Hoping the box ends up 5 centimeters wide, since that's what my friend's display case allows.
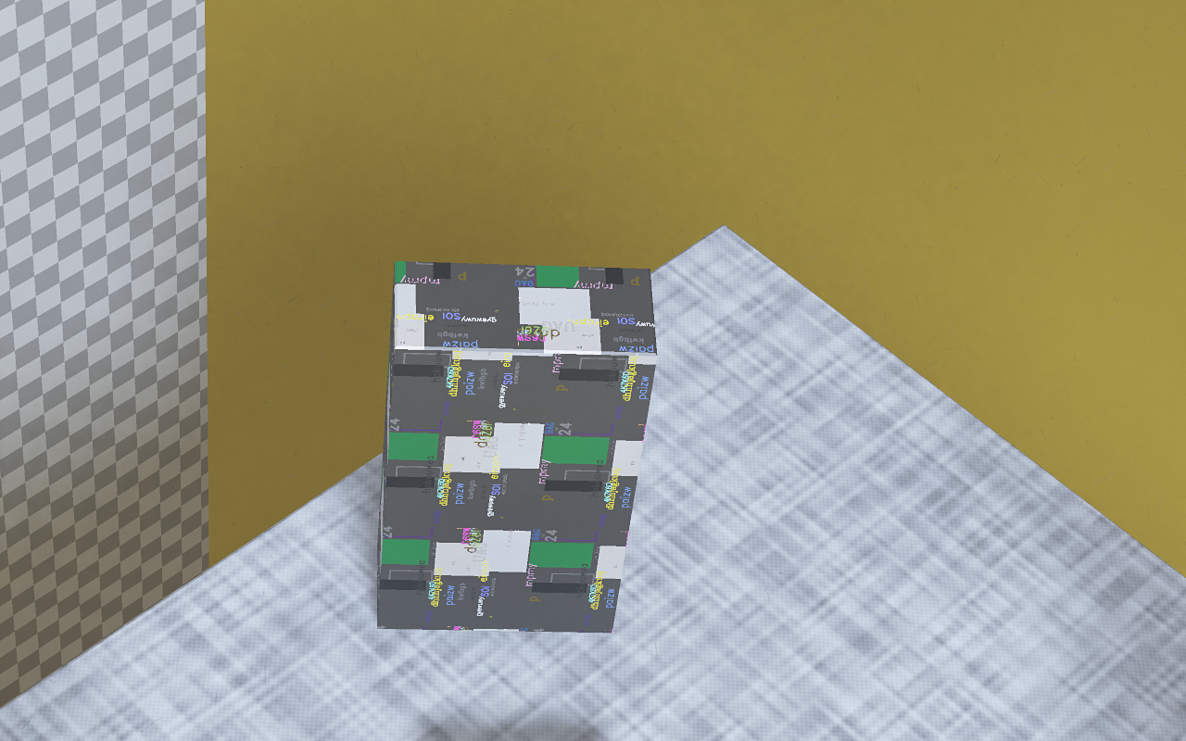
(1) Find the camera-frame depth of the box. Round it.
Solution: In camera coordinates, the box has a depth of 103 centimeters.
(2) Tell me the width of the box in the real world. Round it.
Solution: The physical width of the box comes out to 9 centimeters.
